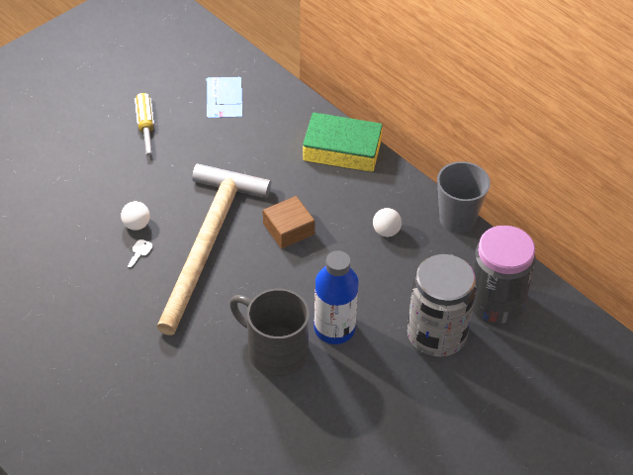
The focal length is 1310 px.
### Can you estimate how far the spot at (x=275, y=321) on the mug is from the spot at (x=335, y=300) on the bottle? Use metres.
Around 0.11 m, point to point.

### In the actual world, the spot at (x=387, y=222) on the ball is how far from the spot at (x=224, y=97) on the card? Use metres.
~0.36 m

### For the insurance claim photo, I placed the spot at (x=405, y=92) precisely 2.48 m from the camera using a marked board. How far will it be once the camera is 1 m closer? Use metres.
That would be 1.48 m.

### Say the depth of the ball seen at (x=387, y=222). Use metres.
Depth: 1.8 m.

